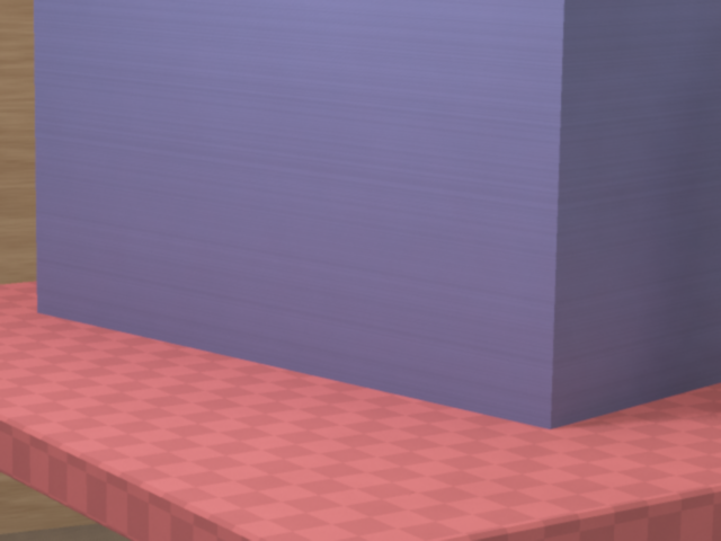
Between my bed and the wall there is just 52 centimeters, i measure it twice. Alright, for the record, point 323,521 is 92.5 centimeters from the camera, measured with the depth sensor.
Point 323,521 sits 92.5 centimeters from the camera.
